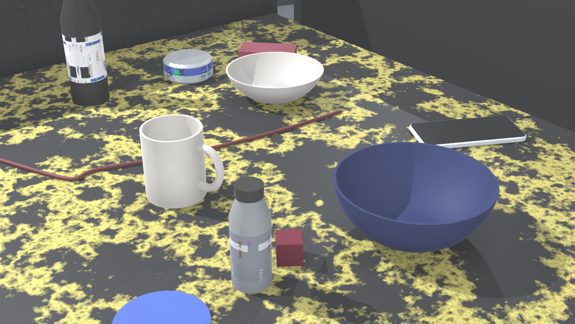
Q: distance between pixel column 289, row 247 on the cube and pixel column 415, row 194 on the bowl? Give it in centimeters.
20.3 centimetres
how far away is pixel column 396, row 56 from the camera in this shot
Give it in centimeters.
145.9 centimetres
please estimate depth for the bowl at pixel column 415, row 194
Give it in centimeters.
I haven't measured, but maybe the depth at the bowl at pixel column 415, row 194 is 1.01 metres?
91.8 centimetres
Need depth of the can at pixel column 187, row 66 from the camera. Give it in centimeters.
124.8 centimetres
